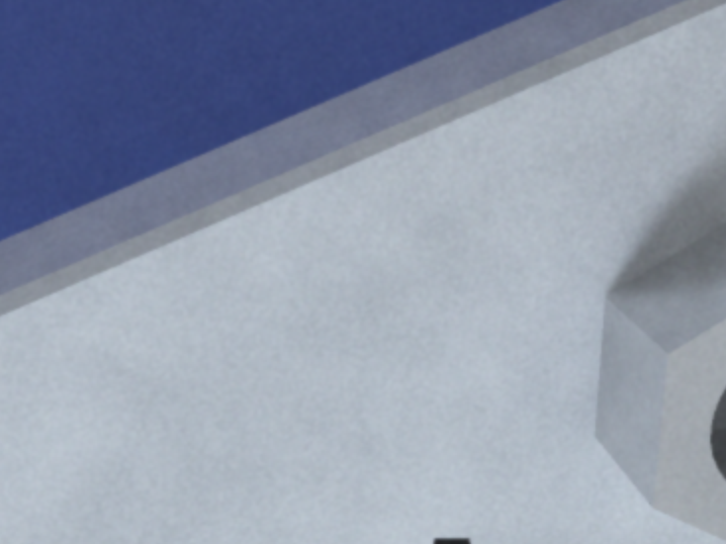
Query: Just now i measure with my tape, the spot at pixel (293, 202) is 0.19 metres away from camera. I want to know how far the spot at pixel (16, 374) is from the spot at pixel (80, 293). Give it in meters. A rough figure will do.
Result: About 0.02 metres.
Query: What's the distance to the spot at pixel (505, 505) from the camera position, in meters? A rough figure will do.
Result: About 0.22 metres.
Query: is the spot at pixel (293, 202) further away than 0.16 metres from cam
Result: Yes.
